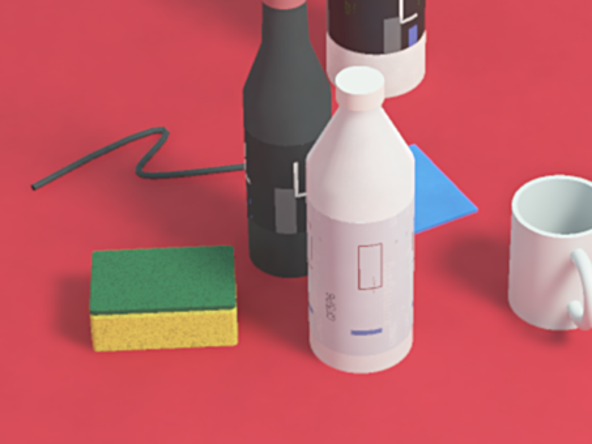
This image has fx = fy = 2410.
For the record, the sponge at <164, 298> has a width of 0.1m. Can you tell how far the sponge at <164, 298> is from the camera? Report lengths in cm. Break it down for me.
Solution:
Actual size = 10.0 cm (as stated)
Edge pixels: (90, 301), (235, 295)
Size in pixels = √((235 − 90)² + (301 − 295)²) = 145 px
Depth = focal length × actual size / size in pixels = 2410 × 10.0 / 145 = 166.2 cm
